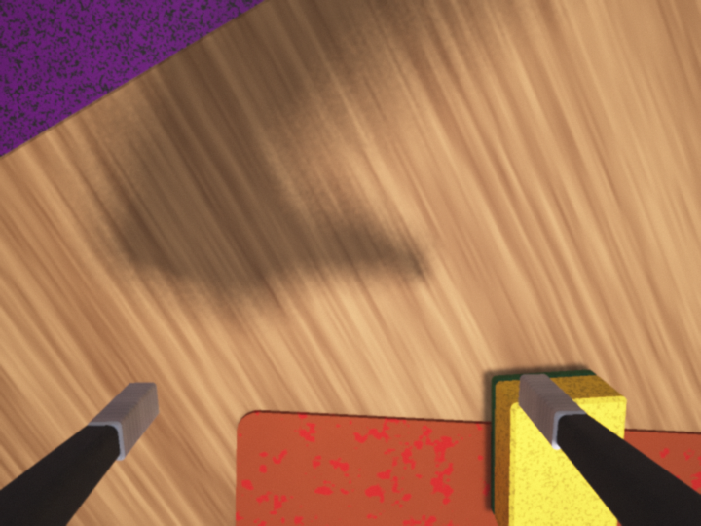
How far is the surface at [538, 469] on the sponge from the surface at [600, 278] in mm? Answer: Around 105 millimetres
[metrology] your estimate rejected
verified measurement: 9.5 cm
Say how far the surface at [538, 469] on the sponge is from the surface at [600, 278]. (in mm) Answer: 95 millimetres
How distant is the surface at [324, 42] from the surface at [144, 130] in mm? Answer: Around 89 millimetres
